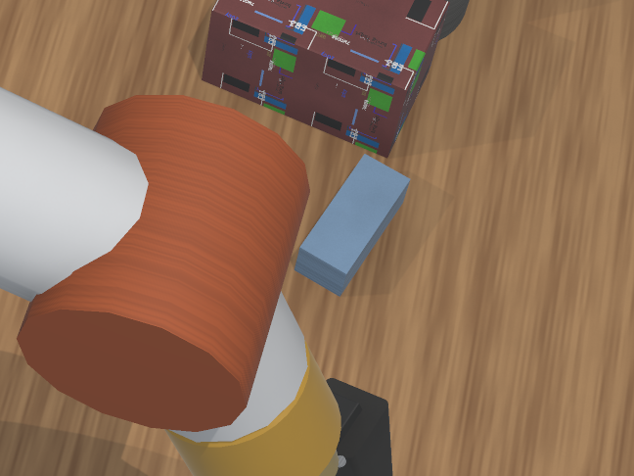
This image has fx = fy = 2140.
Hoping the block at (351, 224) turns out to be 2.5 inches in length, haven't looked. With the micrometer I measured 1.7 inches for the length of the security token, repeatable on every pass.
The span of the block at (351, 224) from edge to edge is 1.3 inches.
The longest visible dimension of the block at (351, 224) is 3 inches.
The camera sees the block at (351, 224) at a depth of 46.2 inches.
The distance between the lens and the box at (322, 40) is 46.5 inches.
